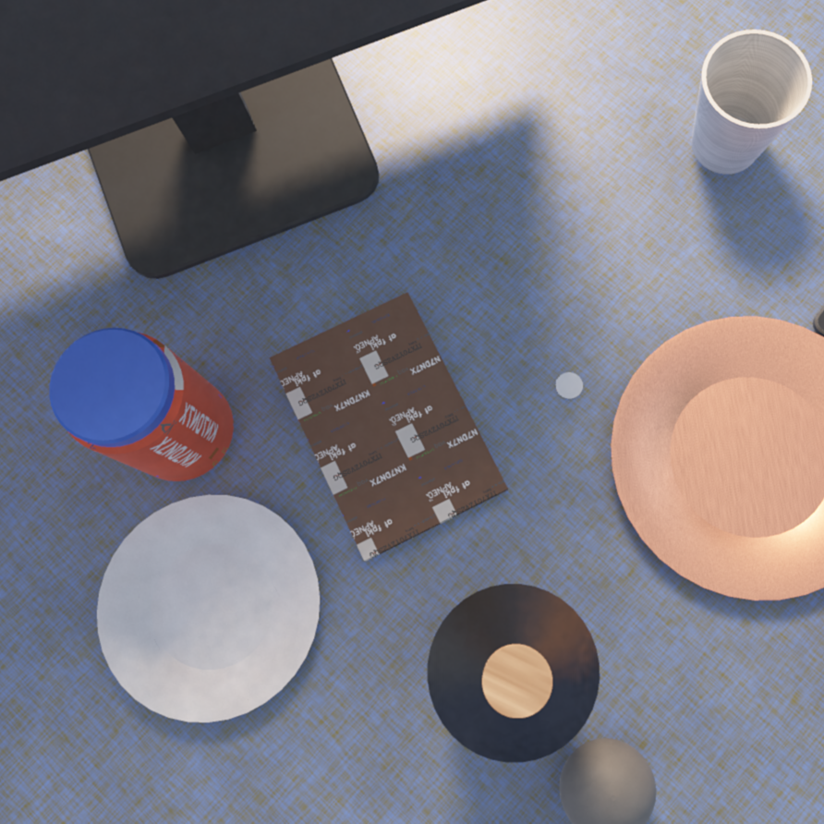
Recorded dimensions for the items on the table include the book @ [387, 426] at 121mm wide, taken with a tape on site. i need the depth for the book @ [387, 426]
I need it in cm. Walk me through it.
Actual size ≈ 12.1 cm, as given
Endpoints: (317, 459), (456, 389)
Size in pixels = √((456 − 317)² + (459 − 389)²) = 156 px
Focal length ≈ 940 px
Distance = focal length × actual size / size in pixels = 940 × 12.1 / 156 = 72.9 cm
